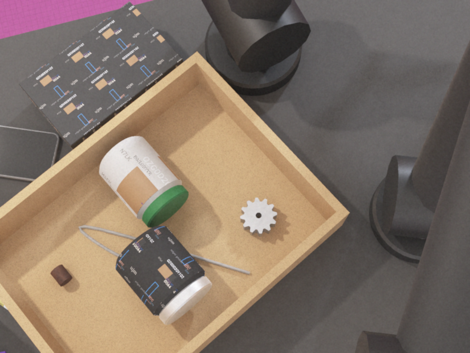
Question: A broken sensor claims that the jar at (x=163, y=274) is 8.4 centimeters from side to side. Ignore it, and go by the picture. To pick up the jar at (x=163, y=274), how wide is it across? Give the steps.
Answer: Distance from the camera ≈ 89.8 cm
Edge pixels: (133, 240), (191, 307)
Span in the image = √((191 − 133)² + (307 − 240)²) = 89 px
Focal length ≈ 720 px
True span = distance from the camera × span in the image / focal length = 89.8 × 89 / 720 = 11.1 cm
